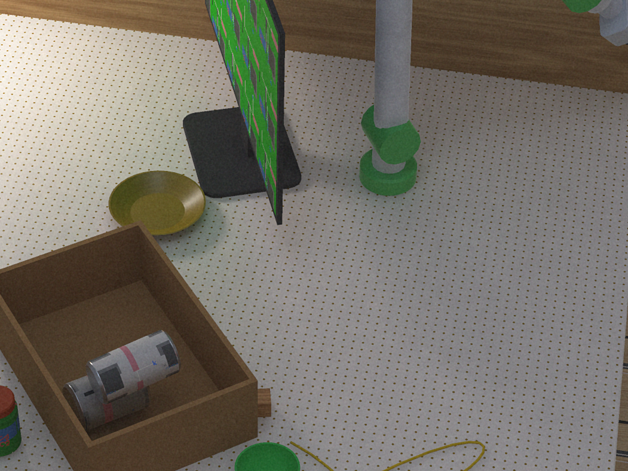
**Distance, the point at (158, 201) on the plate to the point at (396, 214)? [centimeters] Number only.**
39

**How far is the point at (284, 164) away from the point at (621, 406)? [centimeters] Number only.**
119

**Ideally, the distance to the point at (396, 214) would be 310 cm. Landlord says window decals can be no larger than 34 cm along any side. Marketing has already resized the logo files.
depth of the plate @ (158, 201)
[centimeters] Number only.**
308

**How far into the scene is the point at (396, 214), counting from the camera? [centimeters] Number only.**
308

